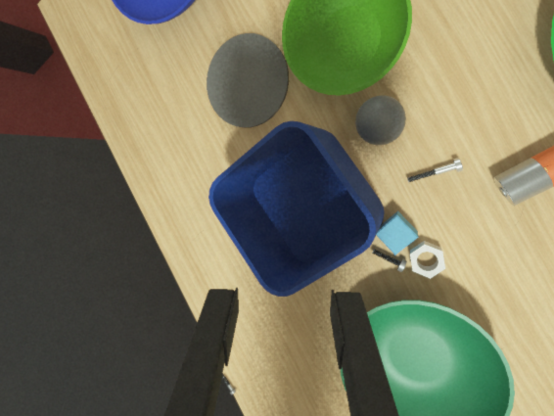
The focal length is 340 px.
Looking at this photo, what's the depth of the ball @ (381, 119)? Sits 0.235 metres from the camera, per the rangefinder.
0.235 metres
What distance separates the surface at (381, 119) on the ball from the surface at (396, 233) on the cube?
about 0.086 metres
